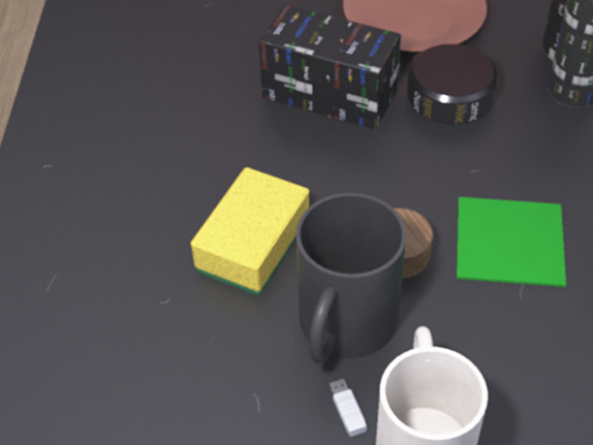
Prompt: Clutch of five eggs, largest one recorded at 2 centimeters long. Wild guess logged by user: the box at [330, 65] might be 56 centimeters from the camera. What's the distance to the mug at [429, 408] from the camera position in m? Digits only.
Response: 0.762

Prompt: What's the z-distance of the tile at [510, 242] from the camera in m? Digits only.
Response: 0.869

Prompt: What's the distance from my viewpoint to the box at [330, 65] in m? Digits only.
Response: 0.93

